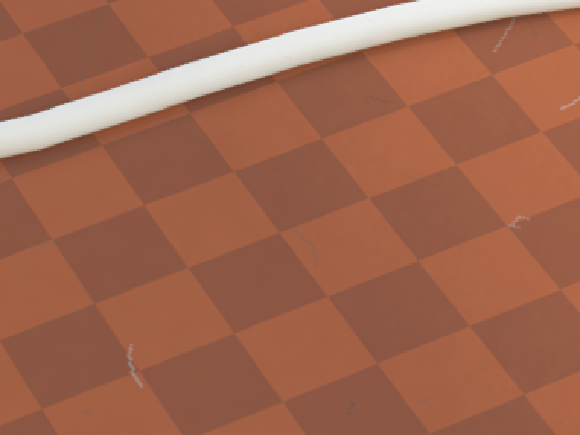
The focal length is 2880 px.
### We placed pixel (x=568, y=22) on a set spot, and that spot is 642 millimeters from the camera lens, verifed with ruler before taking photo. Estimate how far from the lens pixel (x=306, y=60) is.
Roughly 630 millimeters

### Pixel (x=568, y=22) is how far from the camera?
642 millimeters

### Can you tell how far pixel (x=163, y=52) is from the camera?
Roughly 638 millimeters

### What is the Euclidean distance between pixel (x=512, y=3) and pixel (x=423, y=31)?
Roughly 21 millimeters

